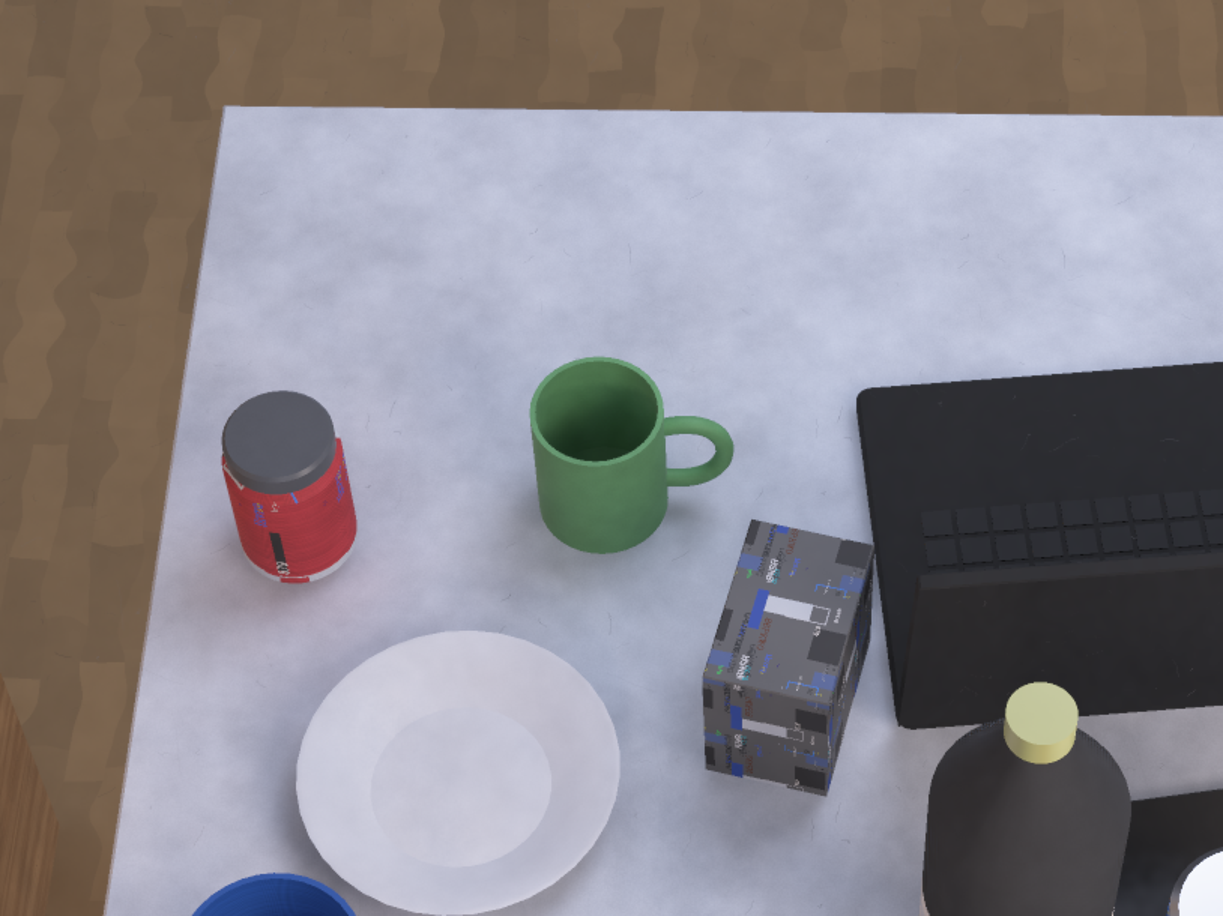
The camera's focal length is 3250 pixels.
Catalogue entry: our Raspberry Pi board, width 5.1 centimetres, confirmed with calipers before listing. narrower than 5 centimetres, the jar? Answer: No.
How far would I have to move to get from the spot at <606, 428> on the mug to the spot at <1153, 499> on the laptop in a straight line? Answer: 30 centimetres.
